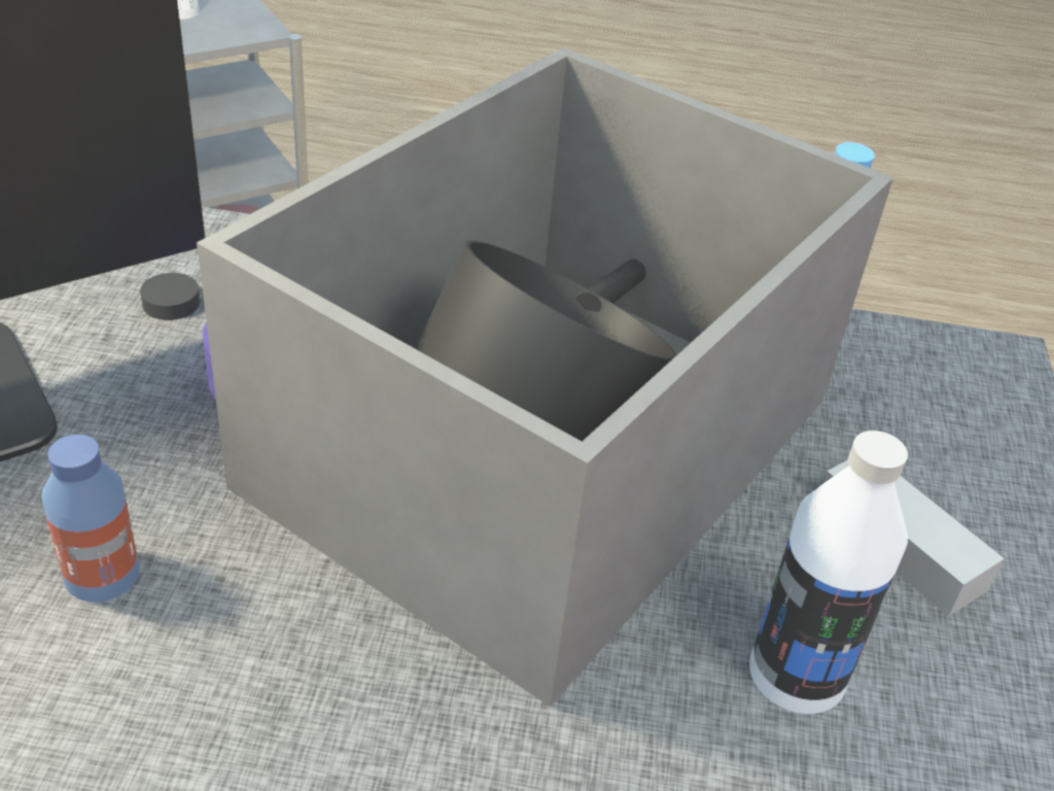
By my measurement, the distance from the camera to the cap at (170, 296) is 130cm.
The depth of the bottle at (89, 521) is 94.9cm.
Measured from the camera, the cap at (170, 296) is 130cm away.
